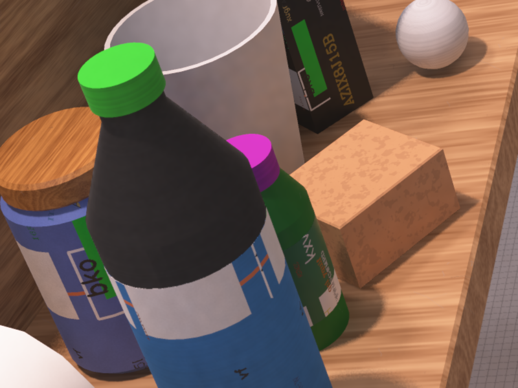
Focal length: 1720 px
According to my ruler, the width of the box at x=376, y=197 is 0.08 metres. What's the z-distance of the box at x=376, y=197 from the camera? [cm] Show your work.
Real size = 8.0 cm (your figure)
Opposite edges: (322, 233), (437, 147)
Apparent size = √((437 − 322)² + (233 − 147)²) = 144 px
Depth = focal length × real size ÷ apparent size = 1720 × 8.0 ÷ 144 = 95.6 cm
